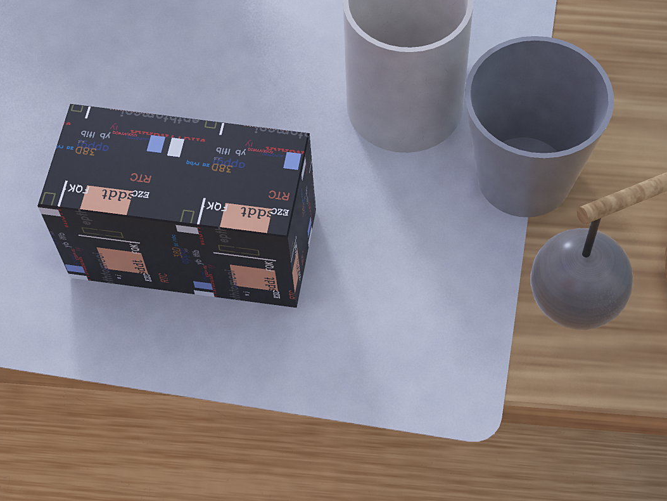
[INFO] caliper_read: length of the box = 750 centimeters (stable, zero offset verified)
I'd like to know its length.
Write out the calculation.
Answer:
750 centimeters can't be right, so I'll go by the picture.
Distance from the camera ≈ 67.9 cm
Edges: (43, 186), (313, 221)
Span in the image = √((313 − 43)² + (221 − 186)²) = 272 px
Focal length ≈ 1280 px
Actual span = distance from the camera × span in the image / focal length = 67.9 × 272 / 1280 = 14.4 cm
